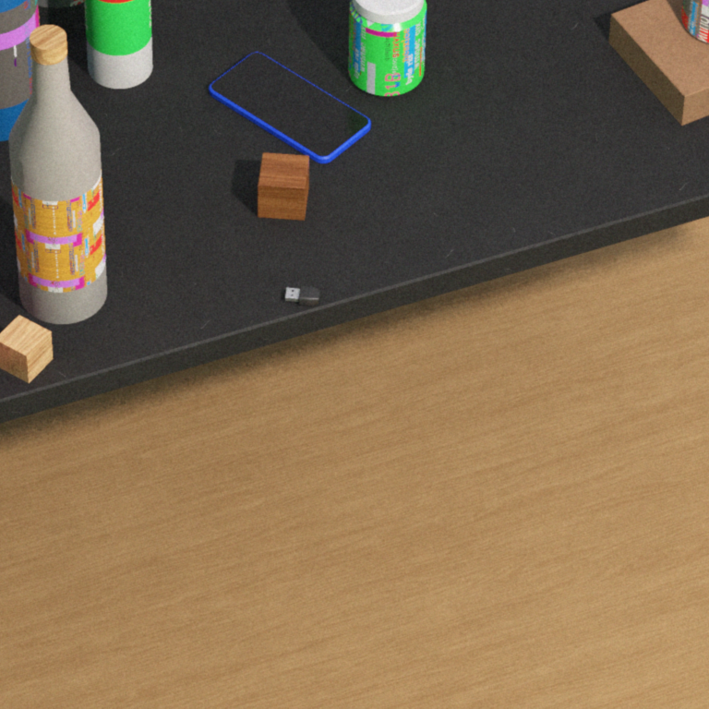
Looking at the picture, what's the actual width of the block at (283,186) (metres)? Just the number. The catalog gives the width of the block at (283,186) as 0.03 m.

0.03

